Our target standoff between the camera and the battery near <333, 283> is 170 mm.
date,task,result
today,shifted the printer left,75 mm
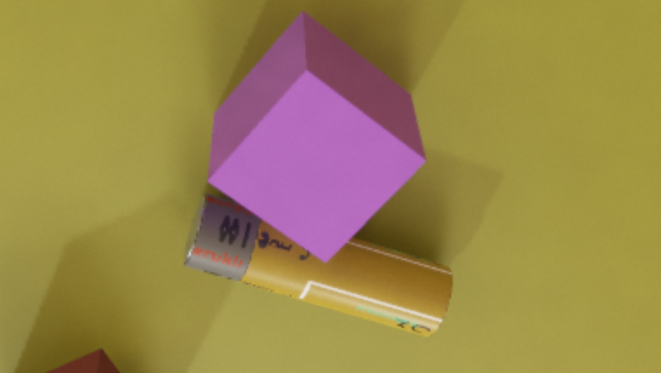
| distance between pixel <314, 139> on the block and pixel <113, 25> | 44 mm |
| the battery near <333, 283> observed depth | 224 mm |
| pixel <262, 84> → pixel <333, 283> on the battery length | 42 mm |
